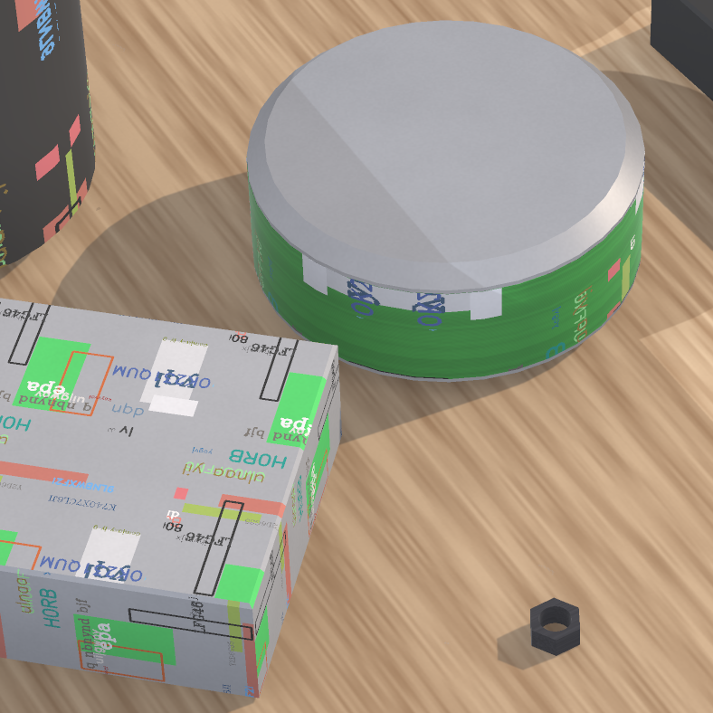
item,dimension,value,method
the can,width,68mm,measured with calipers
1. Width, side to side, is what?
68mm
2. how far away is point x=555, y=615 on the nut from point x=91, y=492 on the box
around 78mm
